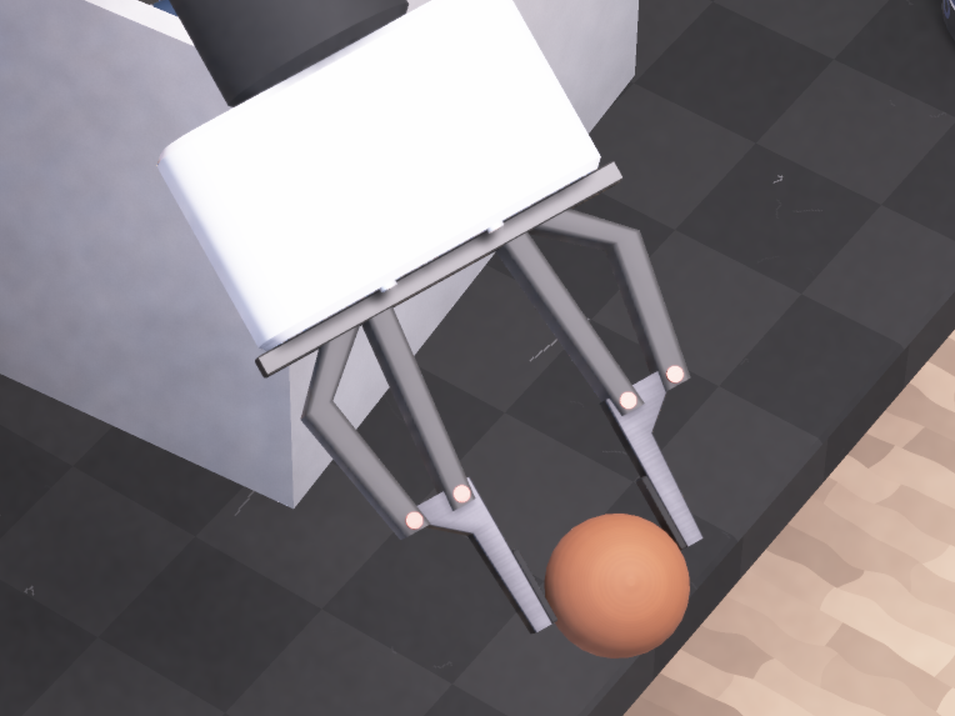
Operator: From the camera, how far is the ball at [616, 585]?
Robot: 1.165 m
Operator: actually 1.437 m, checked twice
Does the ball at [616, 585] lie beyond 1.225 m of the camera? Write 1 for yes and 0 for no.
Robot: 1
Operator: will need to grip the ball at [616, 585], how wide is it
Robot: 0.047 m
